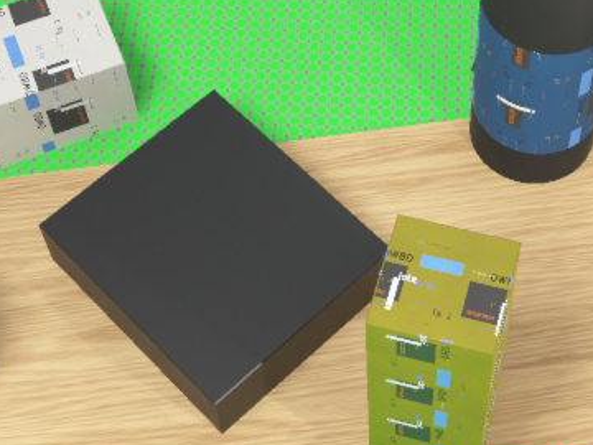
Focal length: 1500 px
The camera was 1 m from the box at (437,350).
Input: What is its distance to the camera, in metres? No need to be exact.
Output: 1 m
